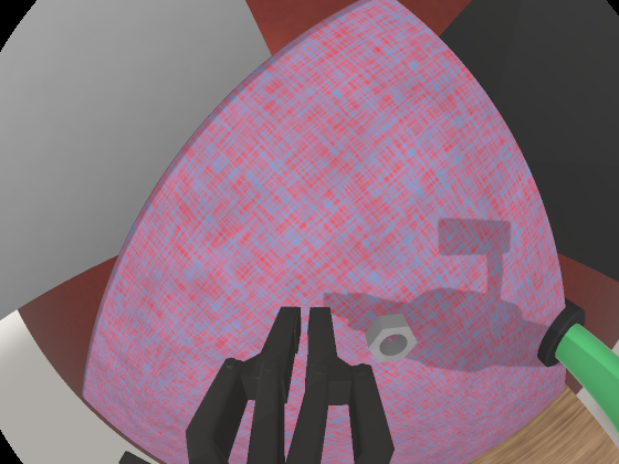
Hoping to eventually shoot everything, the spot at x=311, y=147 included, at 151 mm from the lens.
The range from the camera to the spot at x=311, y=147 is 134 mm.
